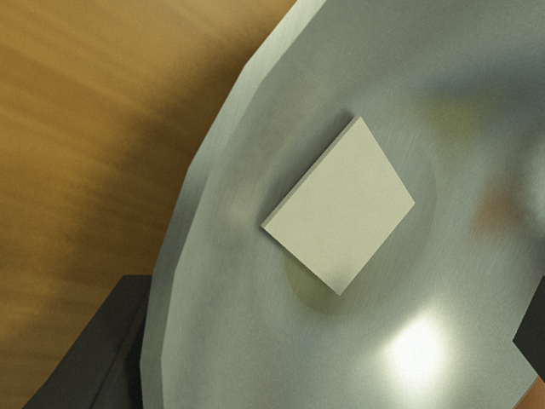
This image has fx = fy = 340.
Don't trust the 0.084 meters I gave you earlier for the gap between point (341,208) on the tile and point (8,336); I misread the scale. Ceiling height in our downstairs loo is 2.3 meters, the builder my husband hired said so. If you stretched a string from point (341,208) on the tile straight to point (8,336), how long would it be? I'd say 0.098 meters.
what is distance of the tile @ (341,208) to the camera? Roughly 0.112 meters.
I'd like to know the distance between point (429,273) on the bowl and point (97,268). ~0.133 meters
